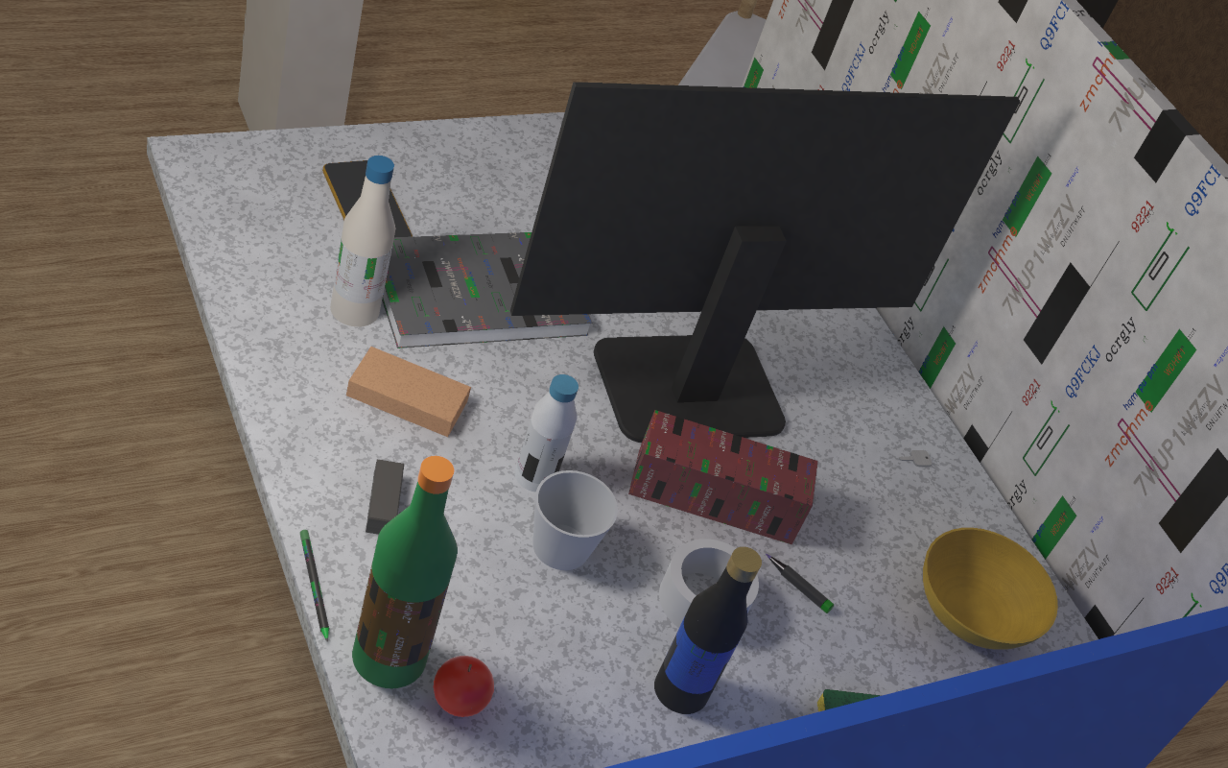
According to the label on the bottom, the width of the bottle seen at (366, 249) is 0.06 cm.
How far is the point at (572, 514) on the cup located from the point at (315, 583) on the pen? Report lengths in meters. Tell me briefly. Approximately 0.3 meters.
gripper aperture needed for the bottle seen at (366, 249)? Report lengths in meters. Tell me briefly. I think there's been a mix-up: it looks like 0.06 meters, not 0.06 cm.
